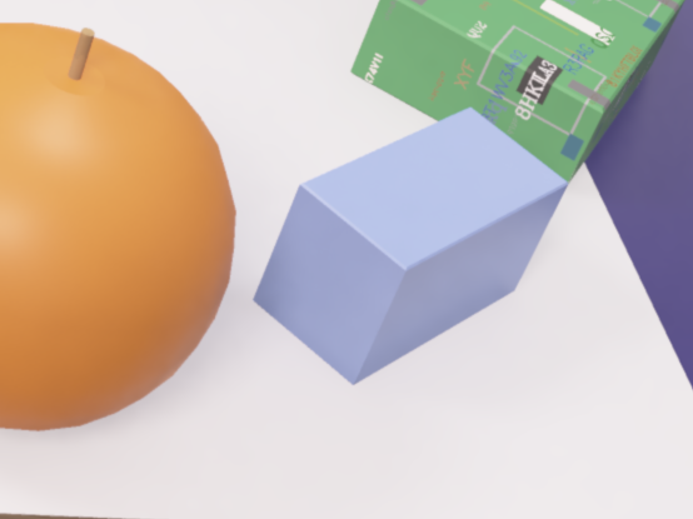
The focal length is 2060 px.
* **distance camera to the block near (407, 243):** 0.446m
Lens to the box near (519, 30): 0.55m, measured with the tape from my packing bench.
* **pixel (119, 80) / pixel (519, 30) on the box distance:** 0.185m
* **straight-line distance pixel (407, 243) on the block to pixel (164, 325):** 0.079m
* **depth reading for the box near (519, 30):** 0.55m
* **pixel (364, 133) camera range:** 0.539m
